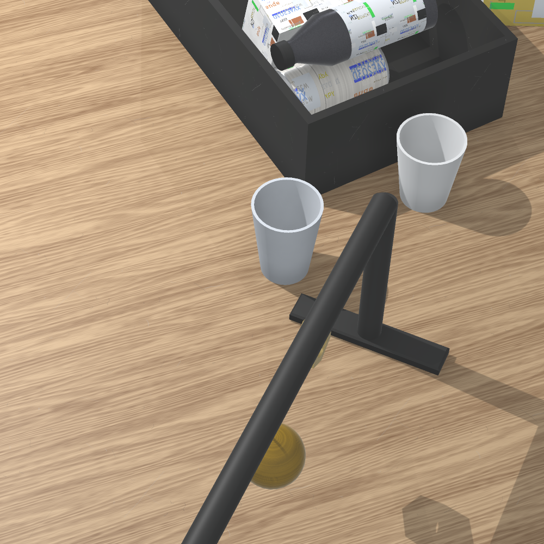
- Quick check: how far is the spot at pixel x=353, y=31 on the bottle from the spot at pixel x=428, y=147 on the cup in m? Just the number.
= 0.15
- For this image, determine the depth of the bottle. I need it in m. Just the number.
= 1.64
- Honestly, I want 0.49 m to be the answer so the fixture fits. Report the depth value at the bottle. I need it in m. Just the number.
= 1.64
